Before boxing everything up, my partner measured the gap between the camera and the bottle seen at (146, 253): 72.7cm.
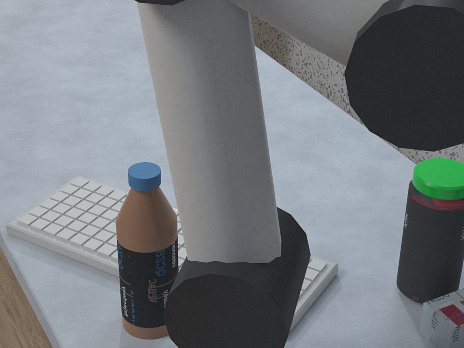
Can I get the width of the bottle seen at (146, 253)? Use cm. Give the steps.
Distance = 72.7 cm (as stated)
Edges: (117, 251), (178, 250)
Apparent span = √((178 − 117)² + (251 − 250)²) = 61 px
Focal length ≈ 910 px
Real span = distance × apparent span / focal length = 72.7 × 61 / 910 = 4.9 cm
